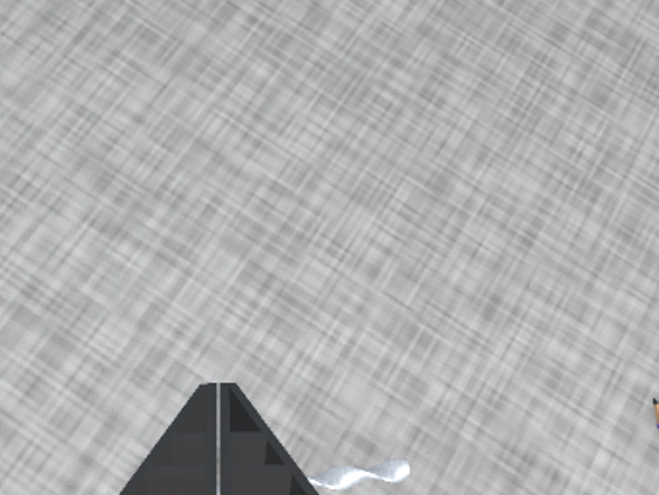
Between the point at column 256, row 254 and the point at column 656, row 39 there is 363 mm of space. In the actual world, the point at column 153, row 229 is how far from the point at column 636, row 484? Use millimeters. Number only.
347

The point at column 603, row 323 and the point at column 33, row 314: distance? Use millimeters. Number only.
373

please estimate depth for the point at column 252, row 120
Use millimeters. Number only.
463

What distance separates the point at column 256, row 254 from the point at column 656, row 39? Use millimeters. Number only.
363

